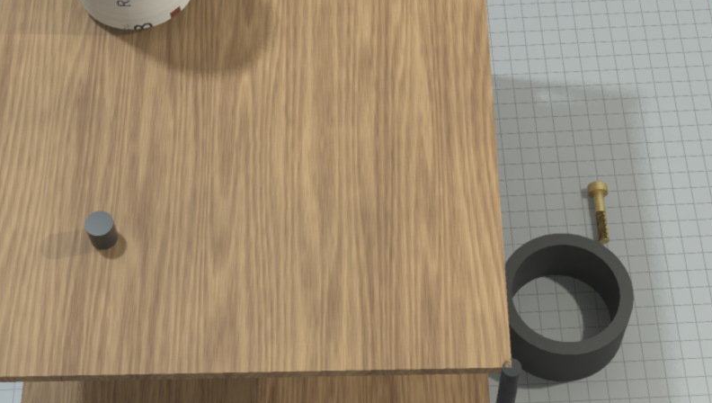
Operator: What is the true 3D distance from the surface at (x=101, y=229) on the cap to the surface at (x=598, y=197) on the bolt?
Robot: Going straight from the surface at (x=101, y=229) on the cap to the surface at (x=598, y=197) on the bolt covers 47cm.
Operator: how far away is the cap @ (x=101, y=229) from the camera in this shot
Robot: Measured from the camera, the cap @ (x=101, y=229) is 71cm away.
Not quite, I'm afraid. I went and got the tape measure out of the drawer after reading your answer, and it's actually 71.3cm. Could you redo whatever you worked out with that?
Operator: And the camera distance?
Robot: The cap @ (x=101, y=229) has a depth from the camera of 71.3cm.
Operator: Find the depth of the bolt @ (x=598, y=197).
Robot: Measured from the camera, the bolt @ (x=598, y=197) is 106.4cm away.
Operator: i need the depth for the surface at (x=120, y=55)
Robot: The camera is separated from the surface at (x=120, y=55) by 78.6cm.
